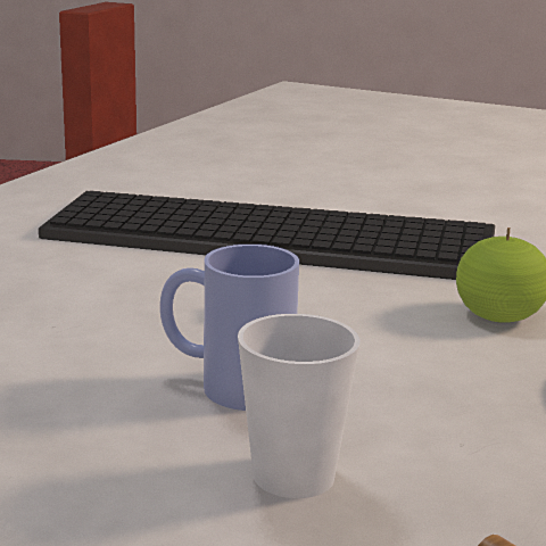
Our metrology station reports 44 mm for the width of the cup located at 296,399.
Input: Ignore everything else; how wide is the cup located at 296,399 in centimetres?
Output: 4.4 cm
